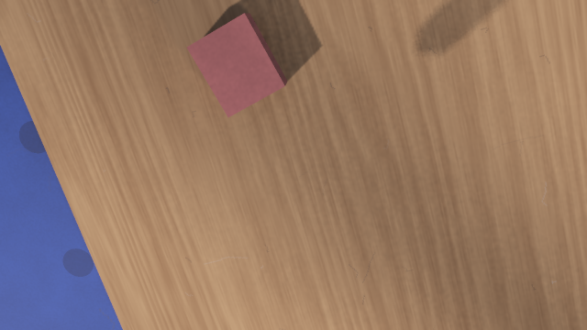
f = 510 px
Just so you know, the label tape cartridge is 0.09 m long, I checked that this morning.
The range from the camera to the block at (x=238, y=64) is 0.153 m.
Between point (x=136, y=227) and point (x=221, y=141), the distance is 0.046 m.
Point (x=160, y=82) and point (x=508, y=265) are 0.137 m apart.
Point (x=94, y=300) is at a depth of 0.194 m.
